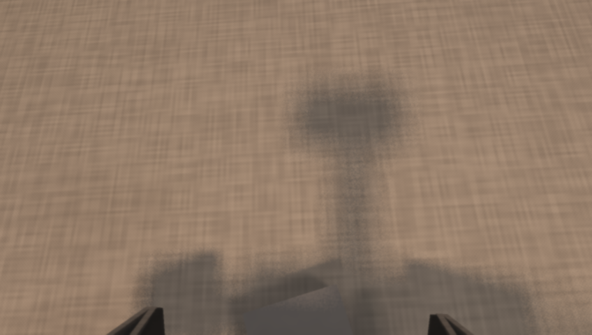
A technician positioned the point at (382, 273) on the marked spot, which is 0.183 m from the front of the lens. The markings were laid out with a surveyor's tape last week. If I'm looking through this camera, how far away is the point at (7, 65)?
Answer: 0.244 m
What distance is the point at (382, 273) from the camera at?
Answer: 0.183 m
